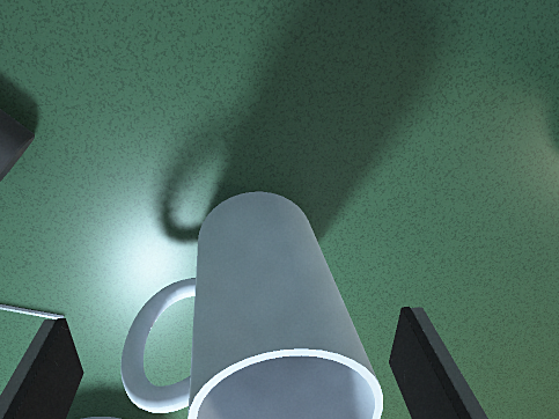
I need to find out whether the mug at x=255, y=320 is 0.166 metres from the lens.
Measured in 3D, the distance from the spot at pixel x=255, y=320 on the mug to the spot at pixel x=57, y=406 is 0.066 metres.
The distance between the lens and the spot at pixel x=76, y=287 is 0.235 metres.
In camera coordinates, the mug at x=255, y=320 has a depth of 0.135 metres.
